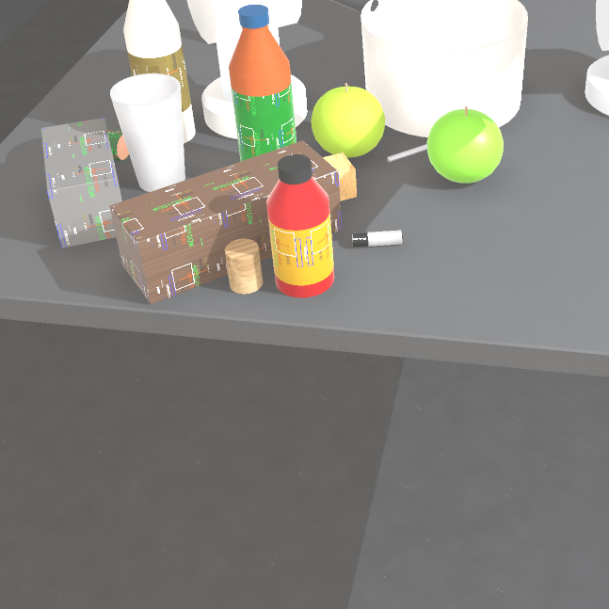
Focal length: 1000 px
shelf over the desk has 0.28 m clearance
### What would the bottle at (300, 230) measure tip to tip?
0.139 m

